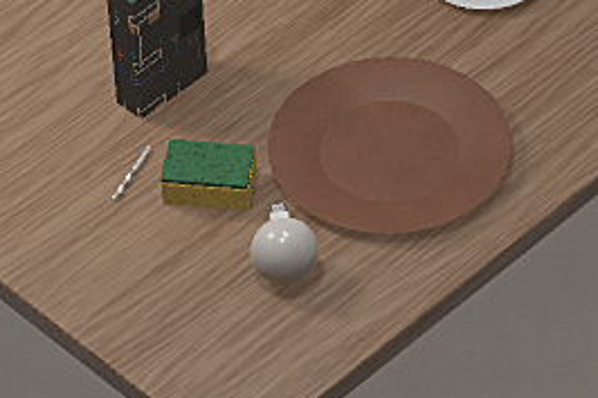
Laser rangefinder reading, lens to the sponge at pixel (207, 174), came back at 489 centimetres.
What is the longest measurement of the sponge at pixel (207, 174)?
12 centimetres.

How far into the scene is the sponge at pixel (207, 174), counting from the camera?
It's 489 centimetres away.

